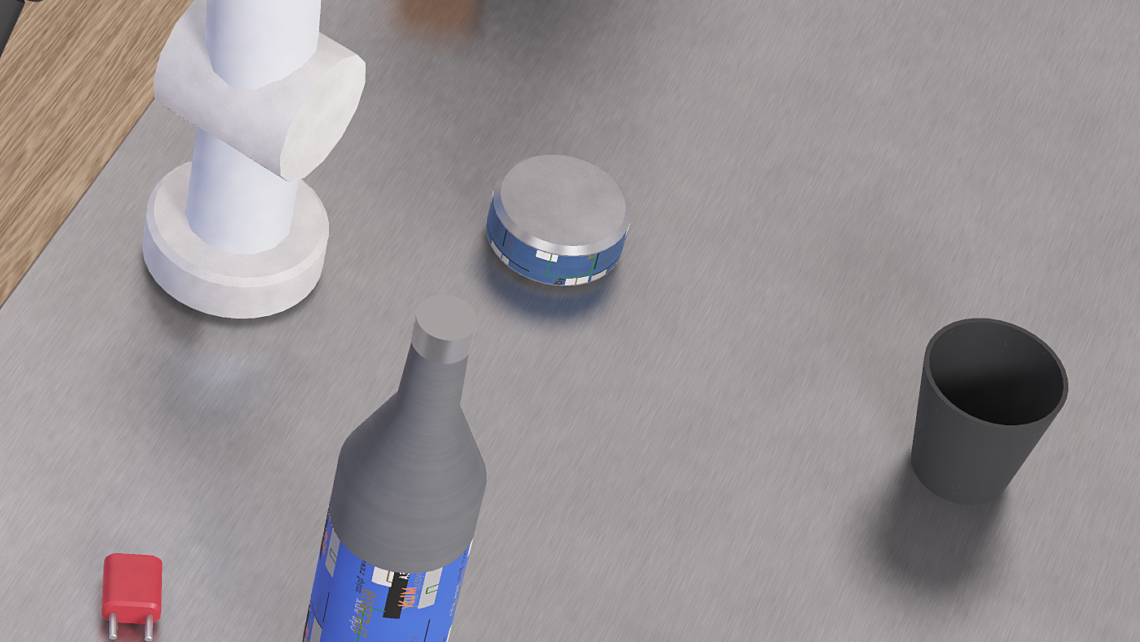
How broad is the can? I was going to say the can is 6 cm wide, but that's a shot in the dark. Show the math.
Depth ≈ 221.0 cm
Endpoints: (490, 203), (626, 237)
Apparent size = √((626 − 490)² + (237 − 203)²) = 140 px
Focal length ≈ 3660 px
Real size = depth × apparent size / focal length = 221.0 × 140 / 3660 = 8.5 cm
